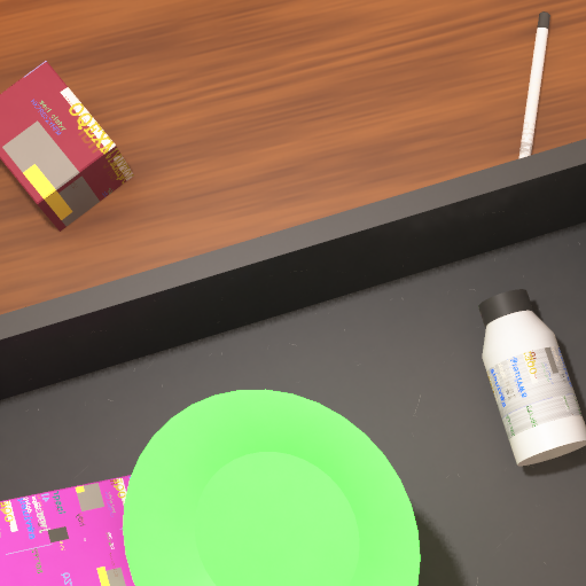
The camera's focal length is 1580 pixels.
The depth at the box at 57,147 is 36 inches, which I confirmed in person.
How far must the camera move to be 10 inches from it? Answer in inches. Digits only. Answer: 26
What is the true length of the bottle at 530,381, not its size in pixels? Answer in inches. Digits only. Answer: 3.9
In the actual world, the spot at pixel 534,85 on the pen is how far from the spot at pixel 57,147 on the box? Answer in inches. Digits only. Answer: 11.4
